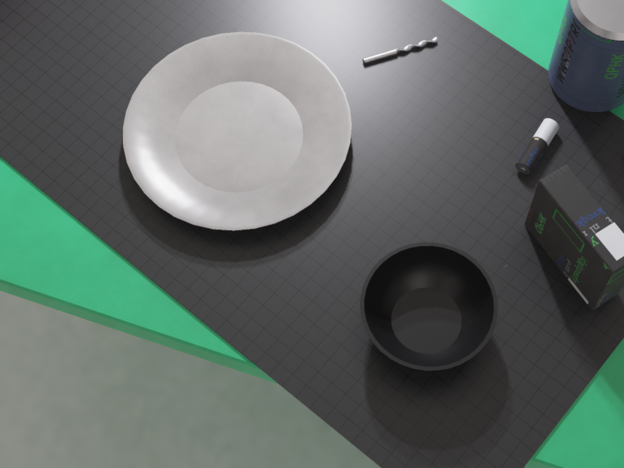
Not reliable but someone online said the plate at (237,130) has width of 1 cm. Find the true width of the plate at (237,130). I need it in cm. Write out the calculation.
Distance from the camera ≈ 87.1 cm
Opposite edges: (123, 130), (350, 130)
Apparent span = 350 - 123 = 227 px
Focal length ≈ 1070 px
Real span = distance from the camera × apparent span / focal length = 87.1 × 227 / 1070 = 18.5 cm
